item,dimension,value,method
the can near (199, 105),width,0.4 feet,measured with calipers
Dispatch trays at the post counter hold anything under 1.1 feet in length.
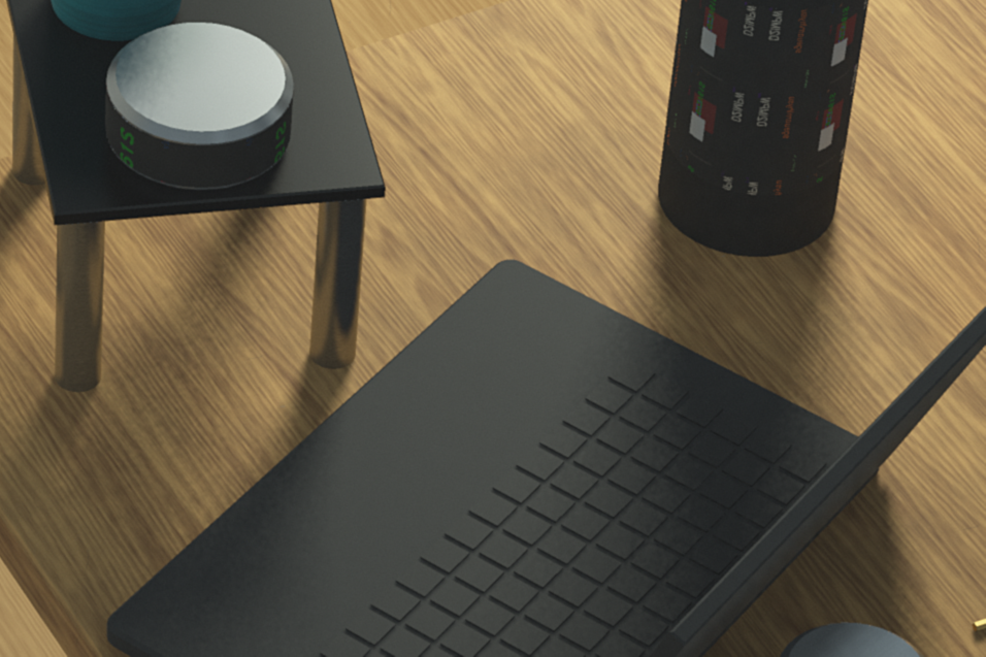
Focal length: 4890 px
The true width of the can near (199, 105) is 0.4 feet.
